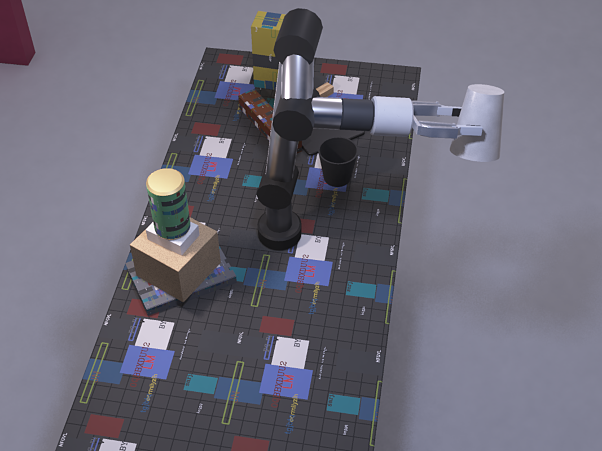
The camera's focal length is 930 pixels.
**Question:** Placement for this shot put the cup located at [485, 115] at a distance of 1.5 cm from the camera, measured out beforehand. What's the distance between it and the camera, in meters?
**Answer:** That 1.5 cm doesn't fit this picture. I'd estimate 1.52 m.

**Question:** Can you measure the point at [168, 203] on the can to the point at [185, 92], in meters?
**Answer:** 1.59 m.

